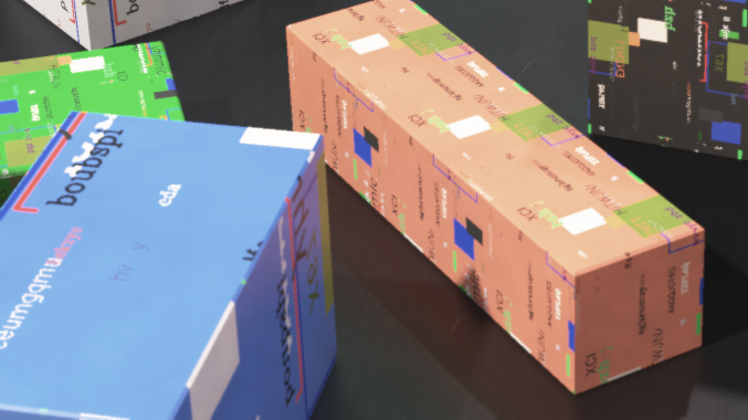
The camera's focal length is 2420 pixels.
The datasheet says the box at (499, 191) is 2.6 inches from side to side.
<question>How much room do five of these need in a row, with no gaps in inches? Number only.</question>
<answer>13</answer>
